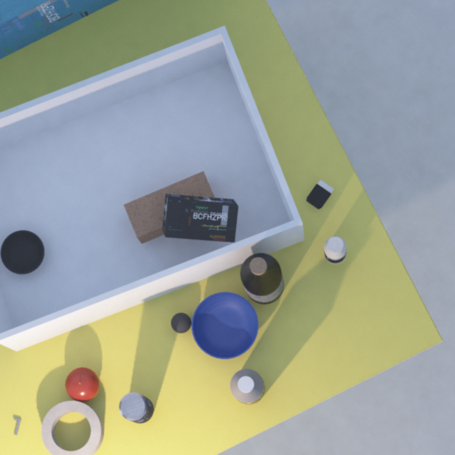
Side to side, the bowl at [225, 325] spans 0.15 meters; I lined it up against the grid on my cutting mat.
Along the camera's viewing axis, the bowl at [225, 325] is 4.14 meters out.
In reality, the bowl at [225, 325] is 0.15 meters wide.
